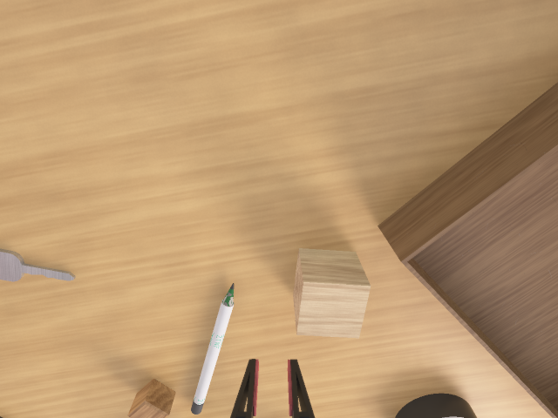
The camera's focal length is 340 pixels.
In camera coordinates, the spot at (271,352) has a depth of 24.4 centimetres.
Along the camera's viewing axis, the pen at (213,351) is 23.2 centimetres out.
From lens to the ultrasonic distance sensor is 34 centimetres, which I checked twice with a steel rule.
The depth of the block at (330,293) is 18.2 centimetres.
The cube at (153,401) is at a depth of 23.7 centimetres.
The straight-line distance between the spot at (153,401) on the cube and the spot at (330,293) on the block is 15.4 centimetres.
